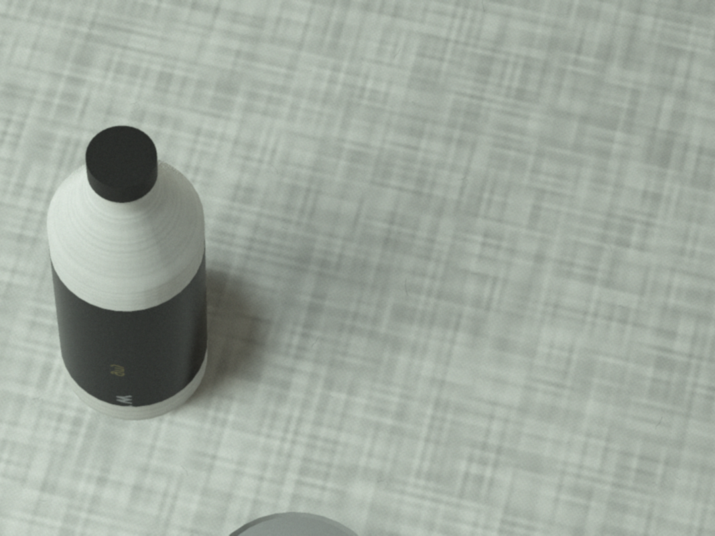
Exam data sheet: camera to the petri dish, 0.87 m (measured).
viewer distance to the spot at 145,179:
1.32 m
